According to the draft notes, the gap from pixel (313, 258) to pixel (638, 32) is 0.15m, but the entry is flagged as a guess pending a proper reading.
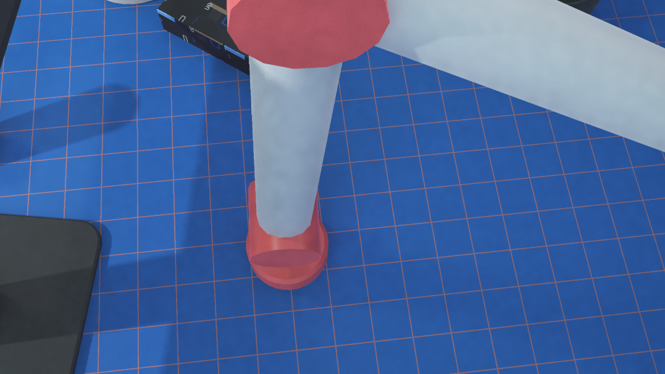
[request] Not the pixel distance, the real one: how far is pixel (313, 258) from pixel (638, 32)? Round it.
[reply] 0.51m
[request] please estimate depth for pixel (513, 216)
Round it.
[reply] 0.72m
